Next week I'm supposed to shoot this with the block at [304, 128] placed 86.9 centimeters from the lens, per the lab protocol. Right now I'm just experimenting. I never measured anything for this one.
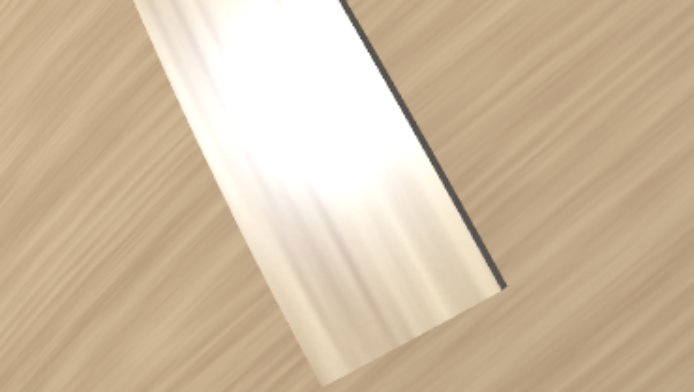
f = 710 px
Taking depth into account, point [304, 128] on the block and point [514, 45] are 4.7 centimeters apart.
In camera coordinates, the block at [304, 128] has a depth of 13.3 centimeters.
